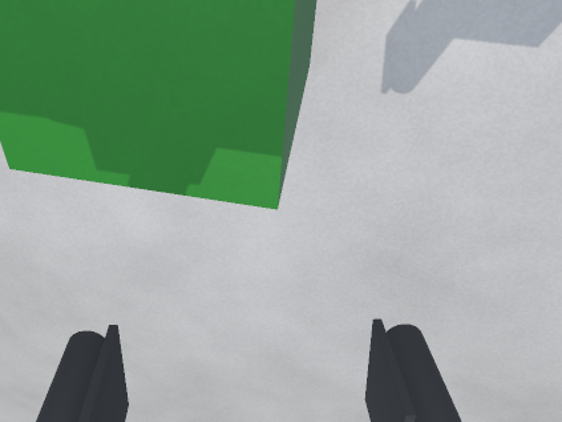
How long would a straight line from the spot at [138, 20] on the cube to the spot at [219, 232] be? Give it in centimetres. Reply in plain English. Measured point to point, the spot at [138, 20] on the cube and the spot at [219, 232] are 8.8 centimetres apart.
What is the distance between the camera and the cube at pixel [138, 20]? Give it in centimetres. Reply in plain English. The z-distance from the camera to the cube at pixel [138, 20] is 6.4 centimetres.
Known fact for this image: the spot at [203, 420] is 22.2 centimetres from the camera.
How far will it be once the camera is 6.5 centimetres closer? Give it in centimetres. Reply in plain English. That would be 15.7 centimetres.
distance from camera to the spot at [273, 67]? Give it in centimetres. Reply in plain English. The distance between the lens and the spot at [273, 67] is 6.6 centimetres.
